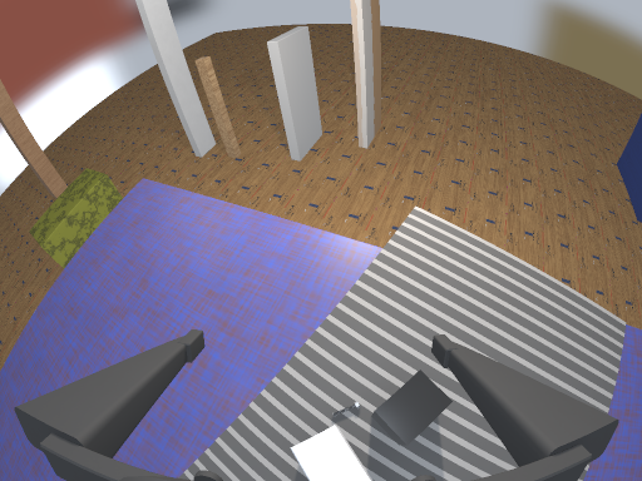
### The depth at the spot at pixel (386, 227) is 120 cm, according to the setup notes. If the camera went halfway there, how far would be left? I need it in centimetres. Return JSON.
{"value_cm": 60}

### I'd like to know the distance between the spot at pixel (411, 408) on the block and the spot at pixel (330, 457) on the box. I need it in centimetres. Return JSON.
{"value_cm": 6.6}

